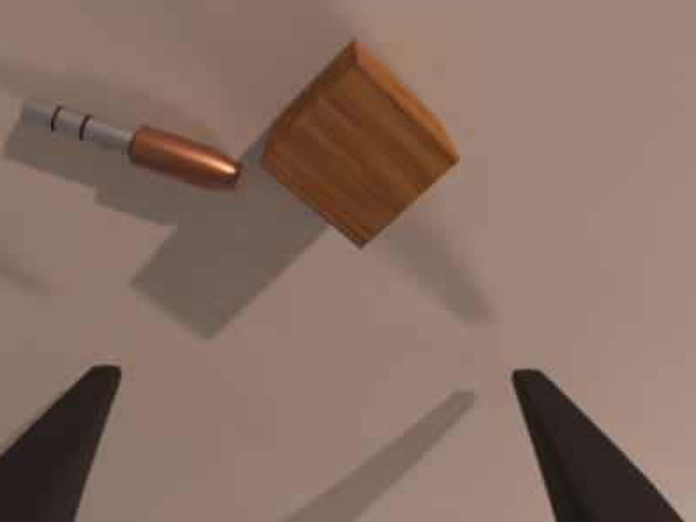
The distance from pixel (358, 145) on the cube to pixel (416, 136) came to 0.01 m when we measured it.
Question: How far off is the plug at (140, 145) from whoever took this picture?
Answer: ~0.111 m

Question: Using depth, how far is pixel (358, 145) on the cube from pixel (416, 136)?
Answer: 0.01 m

